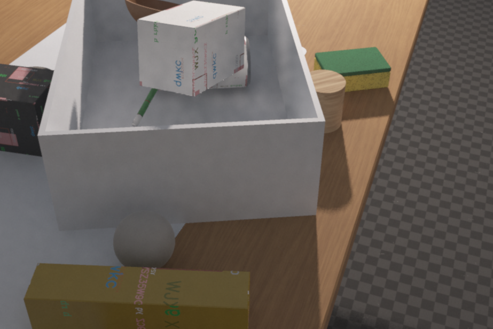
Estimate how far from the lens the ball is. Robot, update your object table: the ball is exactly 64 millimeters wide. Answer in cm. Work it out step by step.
Actual size = 6.4 cm (given)
Edge pixels: (113, 237), (174, 240)
Apparent size = sqrt((174 - 113)^2 + (240 - 237)^2) = 61 px
Focal length ≈ 670 px
Distance from the camera = focal length * actual size / apparent size = 670 * 6.4 / 61 = 70.3 cm
